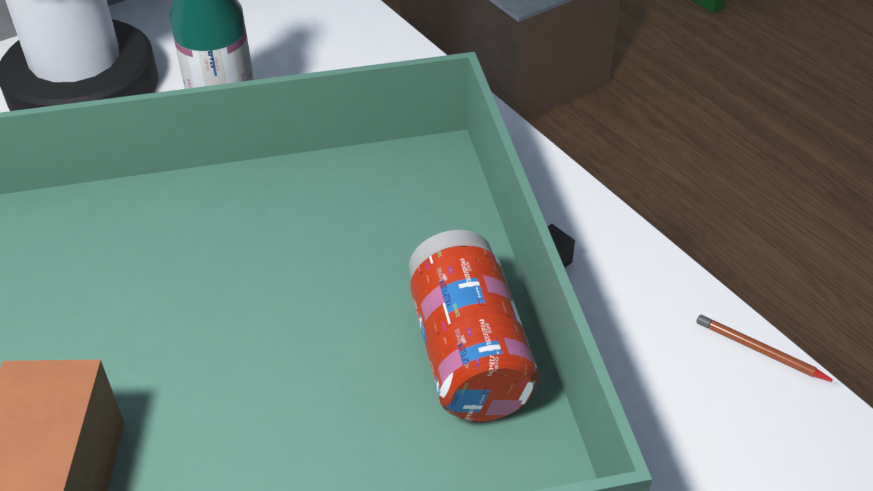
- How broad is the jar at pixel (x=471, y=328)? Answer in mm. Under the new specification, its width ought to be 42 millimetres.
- 61 millimetres
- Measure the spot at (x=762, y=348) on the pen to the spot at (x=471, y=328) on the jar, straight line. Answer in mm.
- 208 millimetres
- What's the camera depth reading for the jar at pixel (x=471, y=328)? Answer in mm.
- 625 millimetres
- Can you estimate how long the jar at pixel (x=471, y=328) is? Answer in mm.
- 128 millimetres
